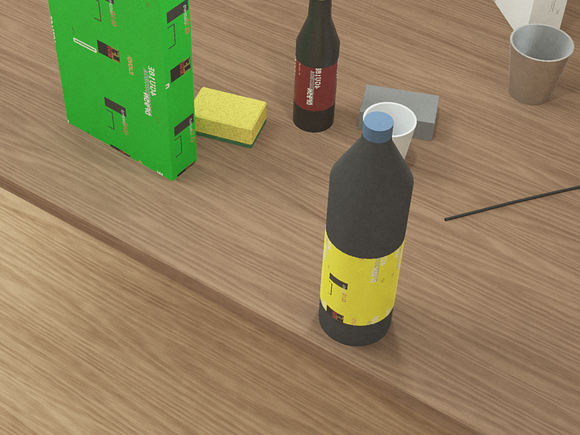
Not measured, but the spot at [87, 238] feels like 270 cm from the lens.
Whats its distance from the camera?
roughly 223.6 cm
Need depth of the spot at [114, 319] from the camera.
roughly 208.5 cm
